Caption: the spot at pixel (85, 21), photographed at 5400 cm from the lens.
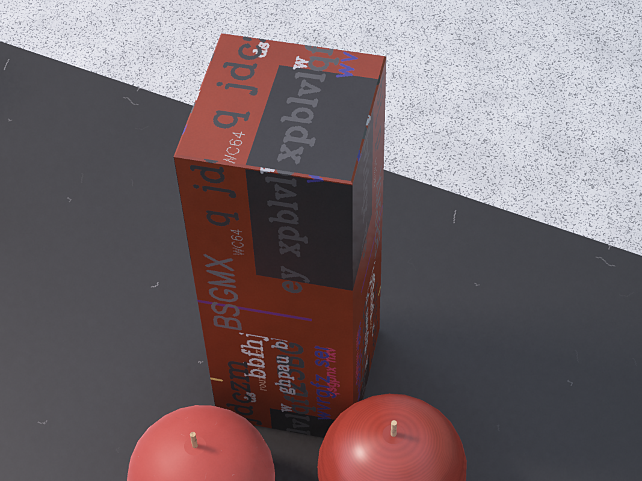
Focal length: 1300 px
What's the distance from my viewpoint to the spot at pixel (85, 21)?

That 5400 cm doesn't fit this picture. I'd estimate 178.4 cm.

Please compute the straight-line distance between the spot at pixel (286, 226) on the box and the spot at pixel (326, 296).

Approximately 4.6 cm.

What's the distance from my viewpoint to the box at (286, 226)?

Approximately 52.3 cm.

